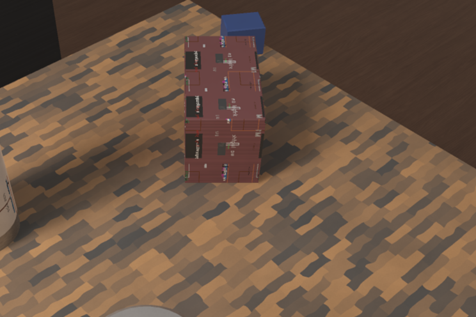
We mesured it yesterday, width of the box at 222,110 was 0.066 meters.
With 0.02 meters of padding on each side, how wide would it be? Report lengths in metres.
0.106
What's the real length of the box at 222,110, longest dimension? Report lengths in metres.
0.14
